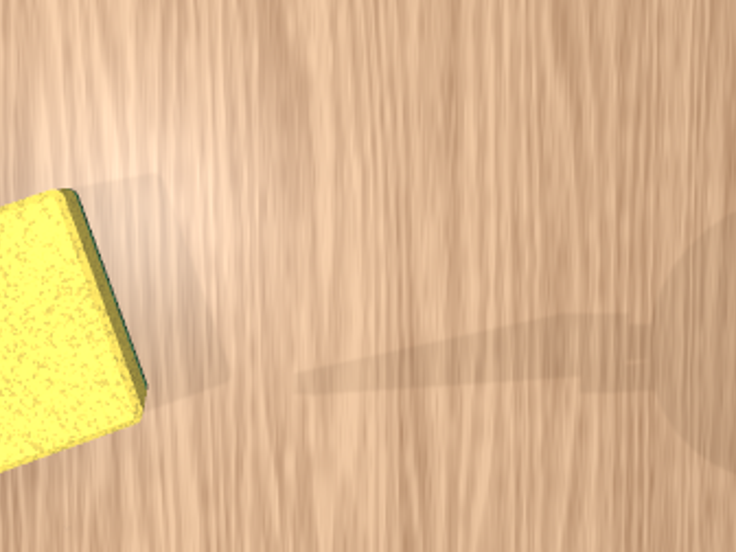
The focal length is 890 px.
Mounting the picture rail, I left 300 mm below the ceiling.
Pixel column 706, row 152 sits 273 mm from the camera.
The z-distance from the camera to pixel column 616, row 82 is 265 mm.
